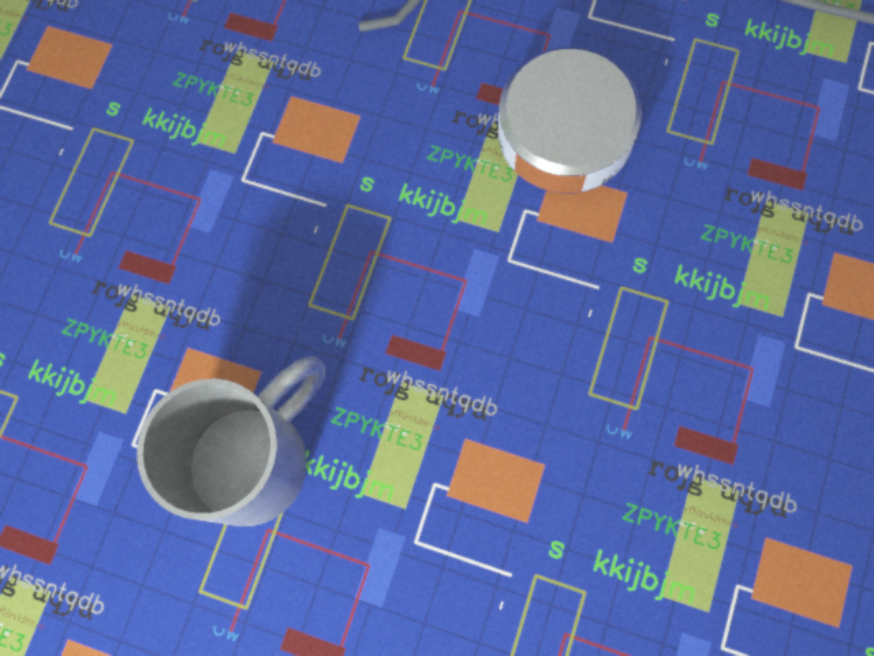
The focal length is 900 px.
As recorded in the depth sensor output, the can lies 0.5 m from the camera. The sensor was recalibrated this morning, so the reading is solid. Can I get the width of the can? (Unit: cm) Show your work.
Depth ≈ 50.0 cm (given)
Edge pixels: (499, 120), (639, 120)
Size in pixels = 639 − 499 = 140 px
True size = depth × size in pixels ÷ focal length = 50.0 × 140 ÷ 900 = 7.8 cm
